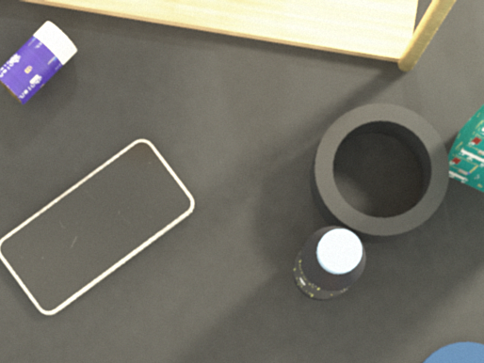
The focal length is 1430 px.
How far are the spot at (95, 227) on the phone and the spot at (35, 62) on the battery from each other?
13.8 centimeters
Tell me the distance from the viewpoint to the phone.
113.3 centimeters
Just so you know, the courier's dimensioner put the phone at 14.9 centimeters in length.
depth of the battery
112.4 centimeters
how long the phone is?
14.9 centimeters
